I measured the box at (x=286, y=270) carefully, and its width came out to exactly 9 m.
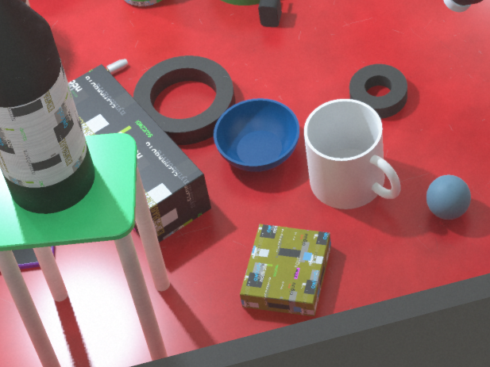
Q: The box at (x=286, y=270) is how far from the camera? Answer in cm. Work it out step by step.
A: 9 m can't be right, so I'll go by the picture.
Actual size ~ 8.1 cm
Endpoints: (247, 264), (324, 274)
Apparent size = sqrt((324 - 247)**2 + (274 - 264)**2) = 78 px
Focal length ~ 1400 px
Depth = focal length * actual size / apparent size = 1400 * 8.1 / 78 = 145.4 cm
